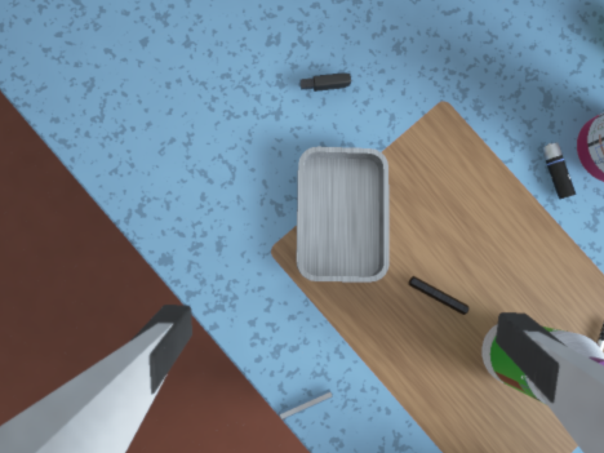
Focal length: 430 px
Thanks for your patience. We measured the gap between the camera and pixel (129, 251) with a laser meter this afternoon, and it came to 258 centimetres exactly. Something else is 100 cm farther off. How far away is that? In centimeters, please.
358 cm
